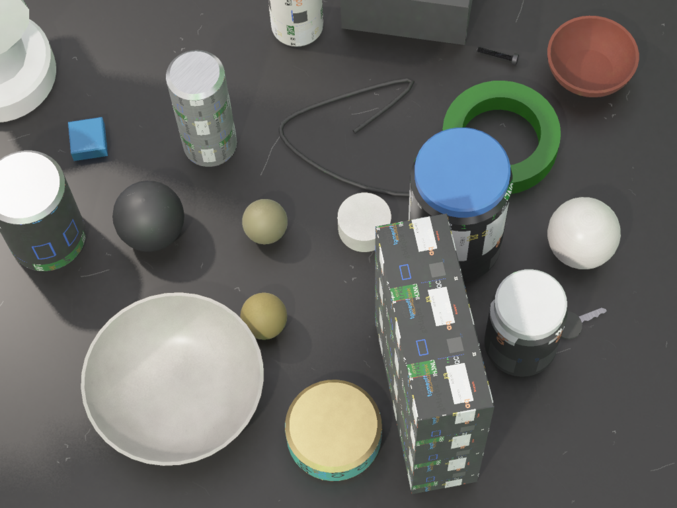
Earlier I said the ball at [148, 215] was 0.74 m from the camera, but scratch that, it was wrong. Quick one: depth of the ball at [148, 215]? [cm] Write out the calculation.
Real size ≈ 6.4 cm
Opposite edges: (123, 191), (173, 241)
Apparent size = √((173 − 123)² + (241 − 191)²) = 71 px
Focal length ≈ 1440 px
Distance from the camera = focal length × real size ÷ apparent size = 1440 × 6.4 ÷ 71 = 129.8 cm
